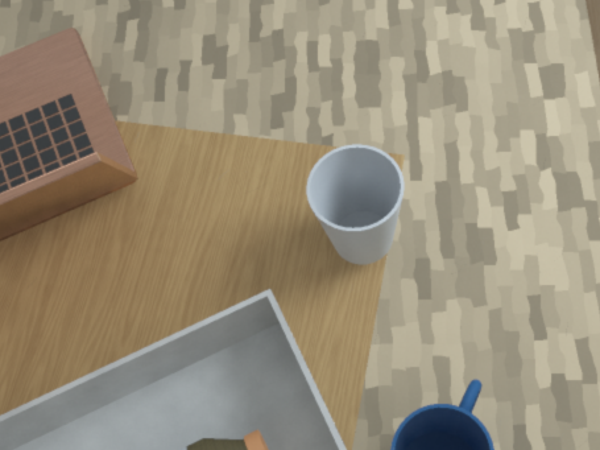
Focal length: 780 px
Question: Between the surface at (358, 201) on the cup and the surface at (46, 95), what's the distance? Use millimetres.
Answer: 374 mm

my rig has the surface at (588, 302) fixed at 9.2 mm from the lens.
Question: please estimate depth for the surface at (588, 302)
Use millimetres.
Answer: I think there's been a mix-up: it looks like 712 mm, not 9.2 mm.

